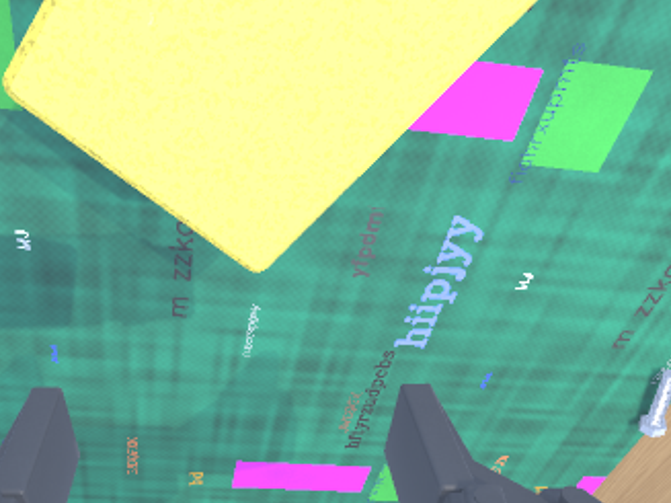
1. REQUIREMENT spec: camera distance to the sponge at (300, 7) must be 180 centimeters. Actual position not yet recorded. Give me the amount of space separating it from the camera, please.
About 9.8 centimeters.
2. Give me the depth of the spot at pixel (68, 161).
About 13.6 centimeters.
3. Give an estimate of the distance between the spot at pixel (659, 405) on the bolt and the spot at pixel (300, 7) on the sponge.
About 20.5 centimeters.
